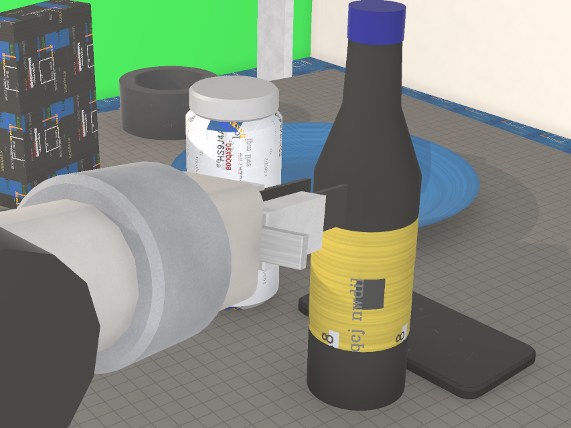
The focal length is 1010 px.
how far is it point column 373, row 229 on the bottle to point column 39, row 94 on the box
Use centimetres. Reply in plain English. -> I get 38.2cm.
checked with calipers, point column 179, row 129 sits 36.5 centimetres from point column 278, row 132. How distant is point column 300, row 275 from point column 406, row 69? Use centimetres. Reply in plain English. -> It comes to 339.6cm.
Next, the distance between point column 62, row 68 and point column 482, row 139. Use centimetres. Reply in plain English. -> I get 43.7cm.
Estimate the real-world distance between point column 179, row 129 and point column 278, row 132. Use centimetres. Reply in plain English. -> It's 36.5cm, as stated.
